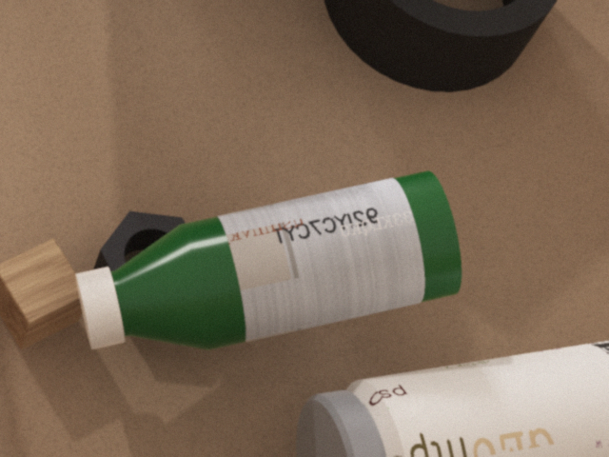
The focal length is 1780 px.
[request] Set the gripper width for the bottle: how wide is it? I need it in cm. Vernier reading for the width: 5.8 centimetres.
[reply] 5.8 centimeters
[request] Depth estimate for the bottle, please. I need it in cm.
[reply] 78 centimeters
